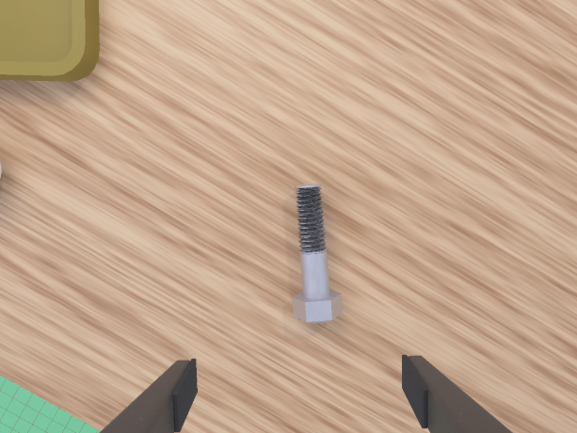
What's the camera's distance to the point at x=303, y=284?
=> 27.6 cm.
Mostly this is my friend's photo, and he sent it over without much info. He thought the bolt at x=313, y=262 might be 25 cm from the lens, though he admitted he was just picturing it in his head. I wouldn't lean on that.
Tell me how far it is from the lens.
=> 26.9 cm.
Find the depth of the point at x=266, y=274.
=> 29.1 cm.
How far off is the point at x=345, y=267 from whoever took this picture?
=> 29 cm.
